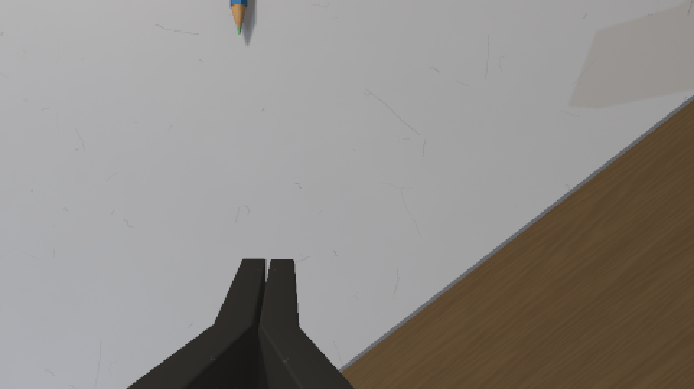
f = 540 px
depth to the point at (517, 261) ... 1.07 meters
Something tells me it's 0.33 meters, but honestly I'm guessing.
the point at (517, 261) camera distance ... 1.07 meters
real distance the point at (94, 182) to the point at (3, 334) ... 0.08 meters
